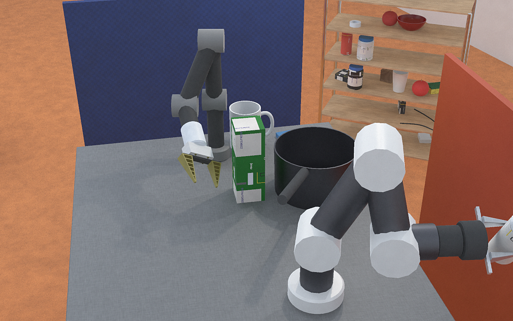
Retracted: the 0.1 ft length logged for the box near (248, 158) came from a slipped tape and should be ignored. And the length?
0.7 ft.

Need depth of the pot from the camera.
5.5 ft.

